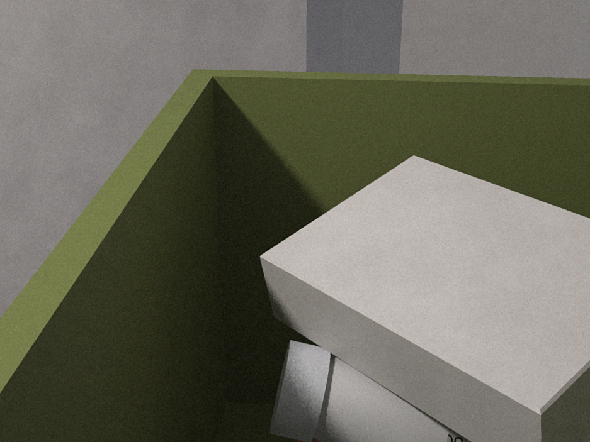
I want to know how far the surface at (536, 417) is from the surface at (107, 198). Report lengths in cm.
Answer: About 12.6 cm, straight-line.
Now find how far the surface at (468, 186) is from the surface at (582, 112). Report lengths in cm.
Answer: My estimate is 8.9 cm.
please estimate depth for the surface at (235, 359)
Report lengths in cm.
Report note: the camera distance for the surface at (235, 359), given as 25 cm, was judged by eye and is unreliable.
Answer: Maybe 40.4 cm.
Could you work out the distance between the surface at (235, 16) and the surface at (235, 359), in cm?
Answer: About 47.8 cm apart.
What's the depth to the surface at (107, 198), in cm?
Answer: Maybe 23 cm.
